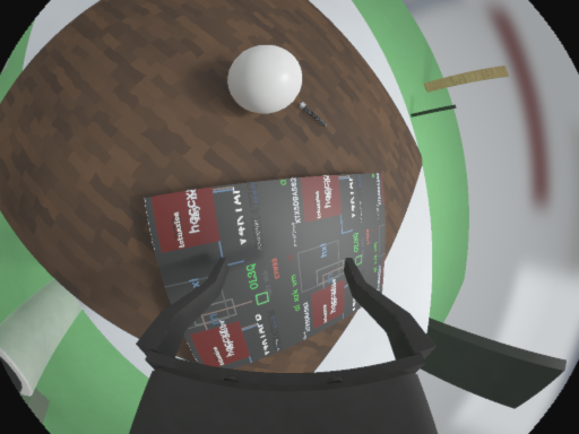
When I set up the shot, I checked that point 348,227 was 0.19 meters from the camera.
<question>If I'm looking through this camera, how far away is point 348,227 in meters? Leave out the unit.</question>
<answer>0.19</answer>
